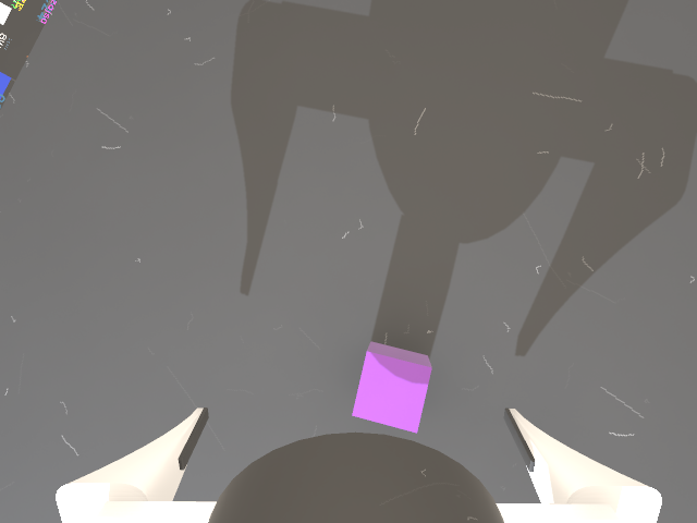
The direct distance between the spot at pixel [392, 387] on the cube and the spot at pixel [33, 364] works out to 161 millimetres.
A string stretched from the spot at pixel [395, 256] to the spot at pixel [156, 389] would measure 117 millimetres.
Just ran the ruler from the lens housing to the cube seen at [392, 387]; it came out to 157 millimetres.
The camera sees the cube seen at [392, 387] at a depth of 157 millimetres.
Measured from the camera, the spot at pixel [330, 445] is 97 millimetres away.
